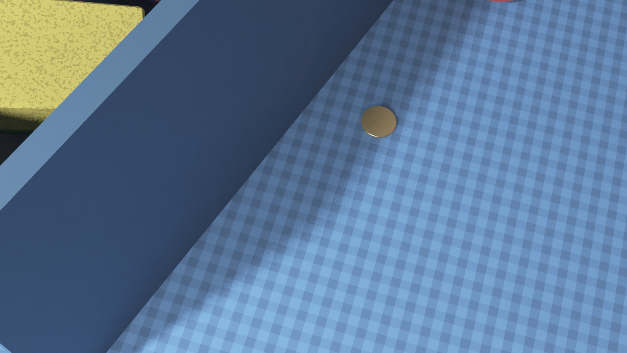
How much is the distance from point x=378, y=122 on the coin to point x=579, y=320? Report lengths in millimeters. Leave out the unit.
186
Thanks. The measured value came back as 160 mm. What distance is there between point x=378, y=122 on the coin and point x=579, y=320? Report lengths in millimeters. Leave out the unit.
160
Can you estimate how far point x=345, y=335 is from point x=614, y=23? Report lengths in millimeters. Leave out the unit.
273
